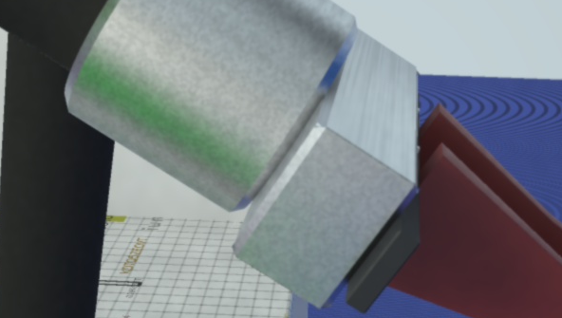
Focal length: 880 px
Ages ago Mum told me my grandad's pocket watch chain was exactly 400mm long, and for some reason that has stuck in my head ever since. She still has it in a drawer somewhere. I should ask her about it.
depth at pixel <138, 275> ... 883mm
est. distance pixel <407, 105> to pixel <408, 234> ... 63mm
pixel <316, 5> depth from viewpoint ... 239mm
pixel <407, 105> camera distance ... 256mm
